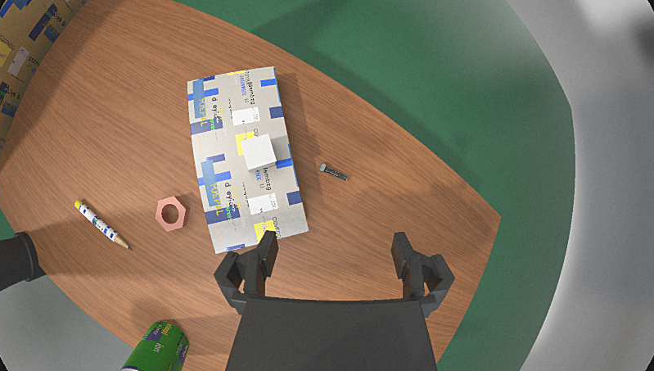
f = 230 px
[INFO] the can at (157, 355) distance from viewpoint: 16 cm.
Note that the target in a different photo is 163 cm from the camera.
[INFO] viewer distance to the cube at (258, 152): 22 cm.
